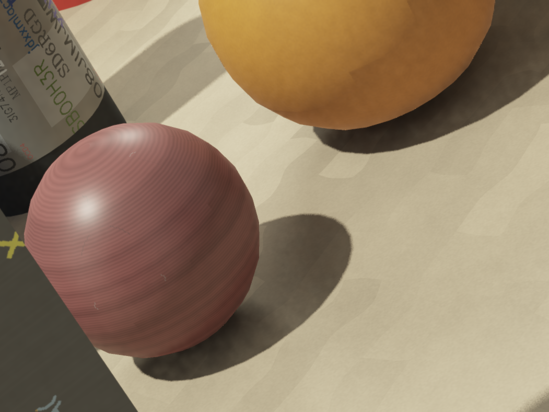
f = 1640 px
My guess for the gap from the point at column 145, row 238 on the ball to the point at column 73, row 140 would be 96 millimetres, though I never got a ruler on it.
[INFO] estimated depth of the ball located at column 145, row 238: 369 millimetres
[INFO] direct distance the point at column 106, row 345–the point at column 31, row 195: 131 millimetres
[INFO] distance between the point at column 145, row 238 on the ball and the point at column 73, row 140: 141 millimetres
